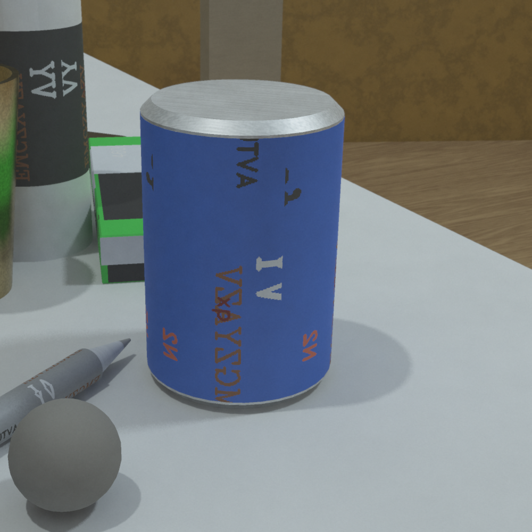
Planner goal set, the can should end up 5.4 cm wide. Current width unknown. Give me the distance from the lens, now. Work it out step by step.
True size: about 7.1 cm
Edge pixels: (143, 243), (337, 243)
Size in the image = 337 - 143 = 194 px
Focal length: about 950 px
Distance = focal length * true size / size in the image = 950 * 7.1 / 194 = 34.8 cm
